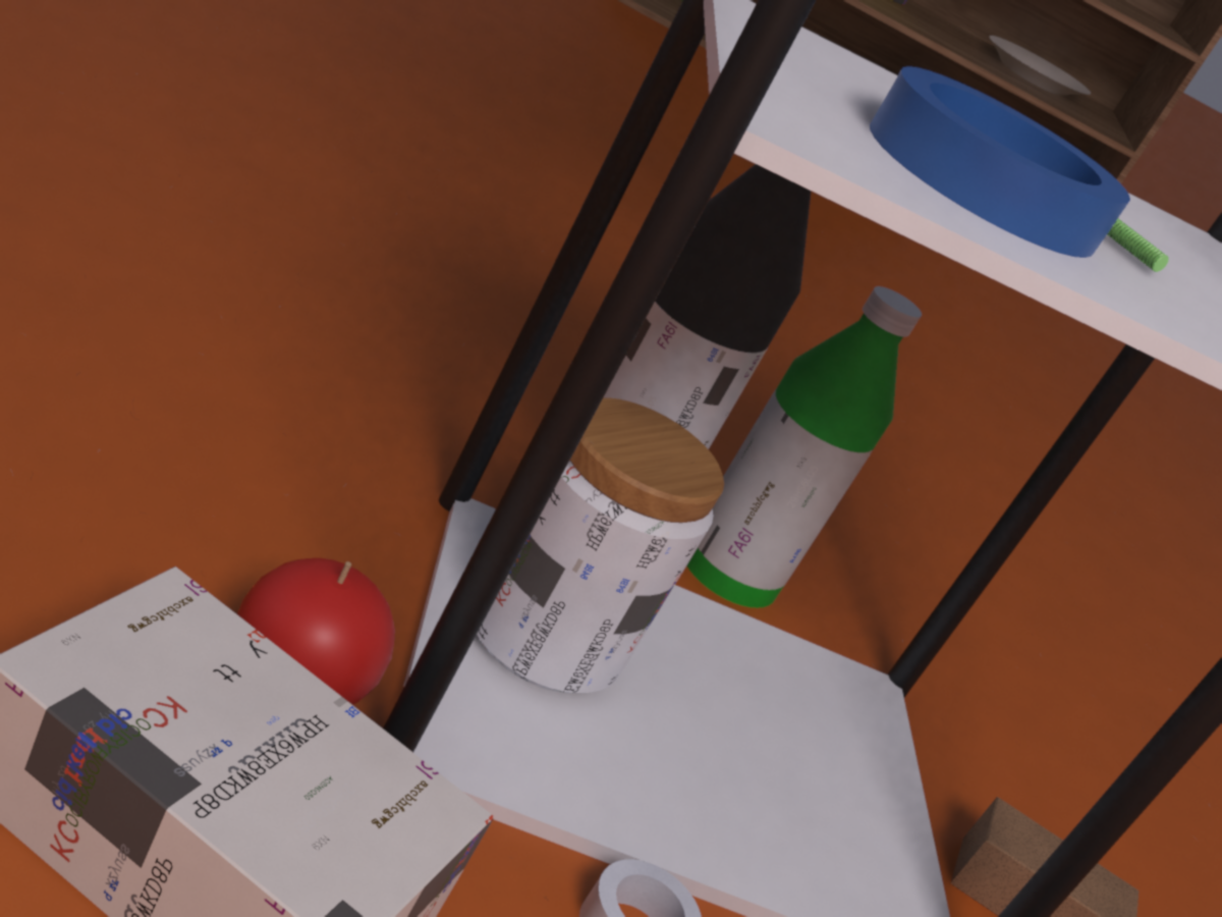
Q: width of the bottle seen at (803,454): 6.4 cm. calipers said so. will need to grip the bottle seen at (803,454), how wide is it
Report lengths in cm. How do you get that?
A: Real span = 6.4 cm (as stated)
Answer: 6.4 cm
